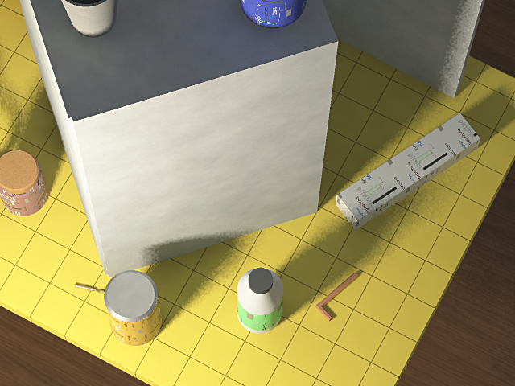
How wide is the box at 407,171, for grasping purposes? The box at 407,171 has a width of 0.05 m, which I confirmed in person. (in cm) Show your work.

Actual size ≈ 5.0 cm (from the question)
No estimate is needed, so the answer is 5.0 cm.
